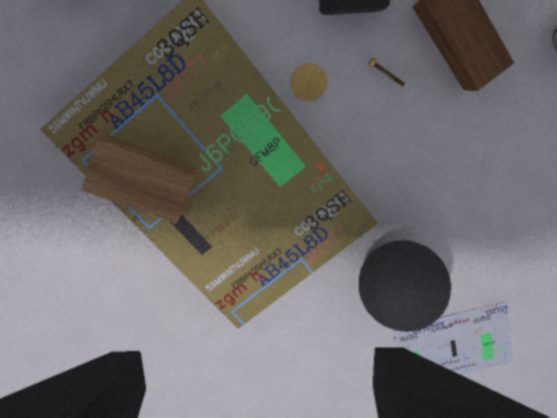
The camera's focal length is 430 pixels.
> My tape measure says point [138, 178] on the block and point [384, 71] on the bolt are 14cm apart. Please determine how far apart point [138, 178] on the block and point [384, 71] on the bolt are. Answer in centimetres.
14
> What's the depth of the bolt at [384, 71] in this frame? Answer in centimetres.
23.1
